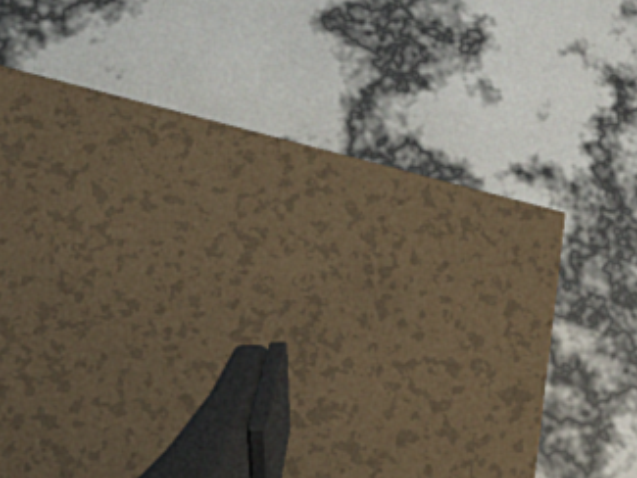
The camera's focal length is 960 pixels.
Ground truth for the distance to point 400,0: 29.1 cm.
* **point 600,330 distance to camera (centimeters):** 26
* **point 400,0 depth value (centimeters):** 29.1
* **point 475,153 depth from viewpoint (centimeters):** 27.5
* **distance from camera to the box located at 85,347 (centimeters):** 20.2
